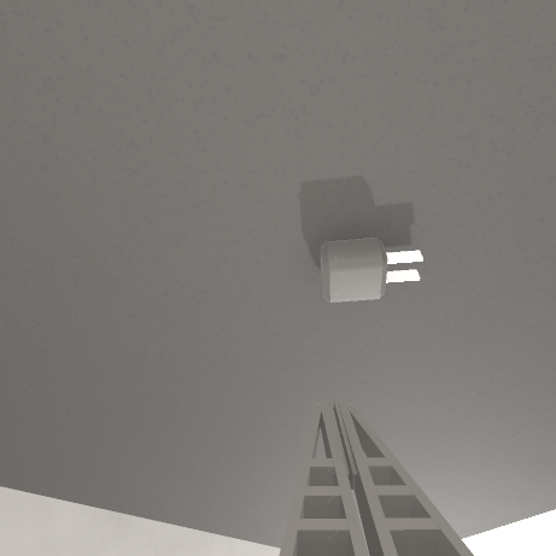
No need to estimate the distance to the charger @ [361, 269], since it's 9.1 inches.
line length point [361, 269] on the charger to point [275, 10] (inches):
5.1
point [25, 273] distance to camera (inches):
10.2
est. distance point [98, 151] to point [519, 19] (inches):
7.5
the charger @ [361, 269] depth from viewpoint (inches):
9.1
